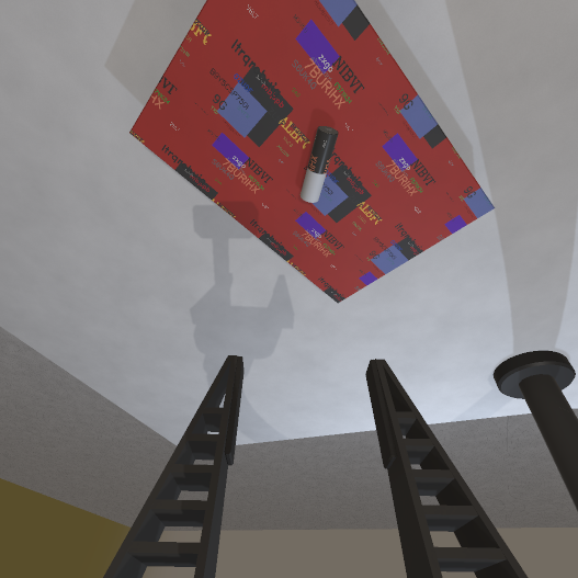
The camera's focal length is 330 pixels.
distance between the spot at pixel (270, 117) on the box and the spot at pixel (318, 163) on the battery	4.4 centimeters
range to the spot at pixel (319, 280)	31.9 centimeters
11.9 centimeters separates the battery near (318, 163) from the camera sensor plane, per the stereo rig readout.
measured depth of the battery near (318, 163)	11.9 centimeters
